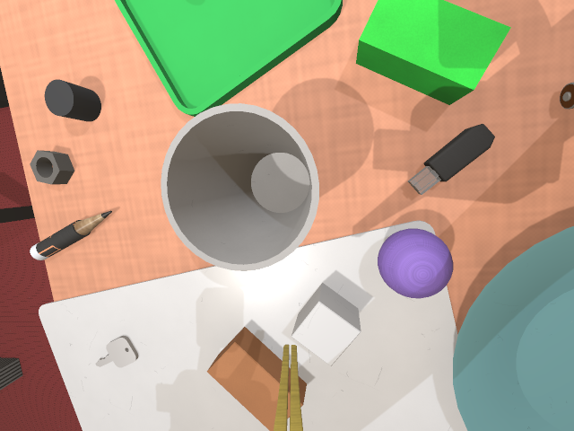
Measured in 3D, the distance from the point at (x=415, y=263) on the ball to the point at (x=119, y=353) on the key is 263 mm.
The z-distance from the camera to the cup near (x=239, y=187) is 191 mm.
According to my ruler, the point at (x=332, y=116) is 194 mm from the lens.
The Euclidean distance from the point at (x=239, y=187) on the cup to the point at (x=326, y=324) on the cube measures 107 mm.
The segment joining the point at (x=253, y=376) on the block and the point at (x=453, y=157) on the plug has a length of 204 mm.
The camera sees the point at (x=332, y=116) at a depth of 194 mm.
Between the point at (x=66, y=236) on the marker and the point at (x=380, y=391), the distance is 283 mm.
